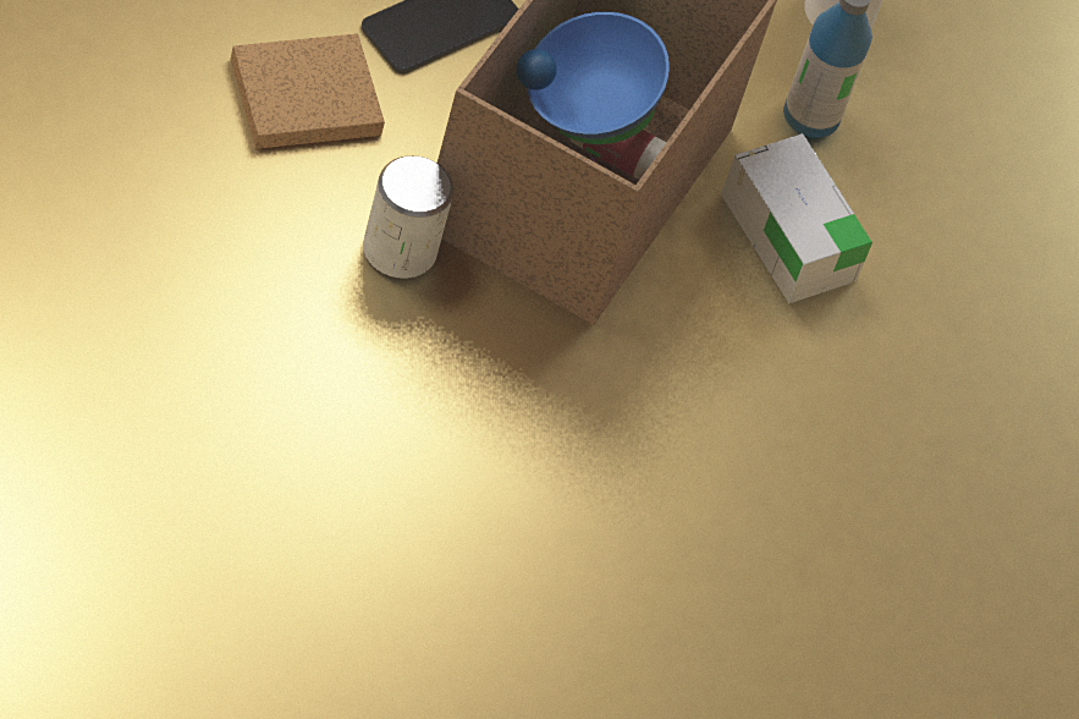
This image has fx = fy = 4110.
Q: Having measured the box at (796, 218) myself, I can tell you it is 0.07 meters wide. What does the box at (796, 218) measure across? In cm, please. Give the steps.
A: Real size ≈ 7.0 cm (from the question)
There's nothing to calculate: the width is 7.0 cm.
